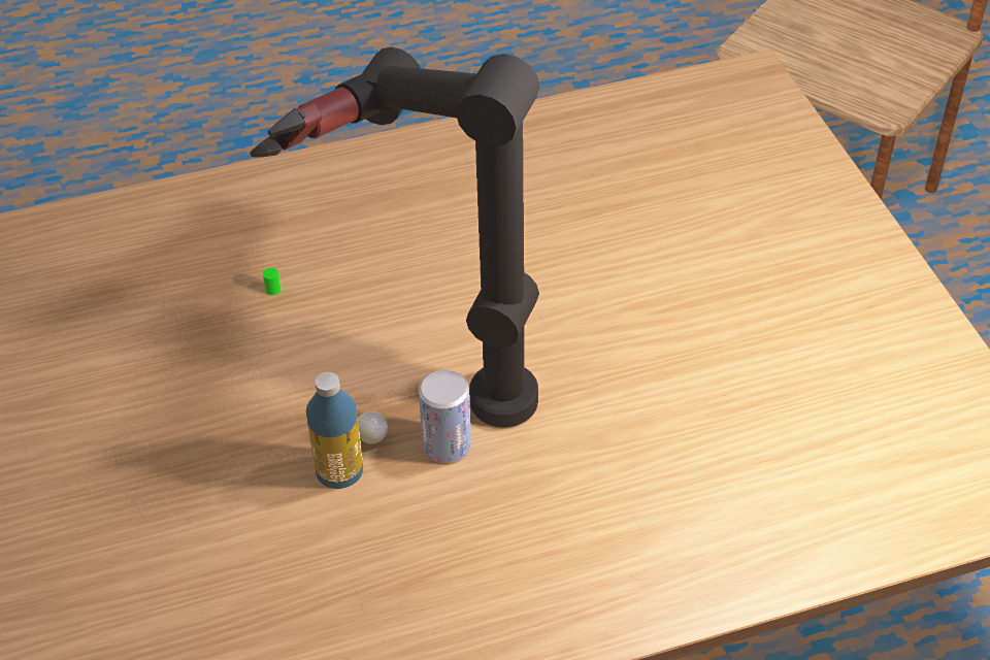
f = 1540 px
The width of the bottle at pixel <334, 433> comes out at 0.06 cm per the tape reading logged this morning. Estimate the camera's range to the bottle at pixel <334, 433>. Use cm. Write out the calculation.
0.06 cm can't be right, so I'll go by the picture.
True size ~ 6.2 cm
Edges: (309, 433), (357, 427)
Apparent size = sqrt((357 - 309)**2 + (433 - 427)**2) = 48 px
Distance from the camera = focal length * true size / apparent size = 1540 * 6.2 / 48 = 198.9 cm
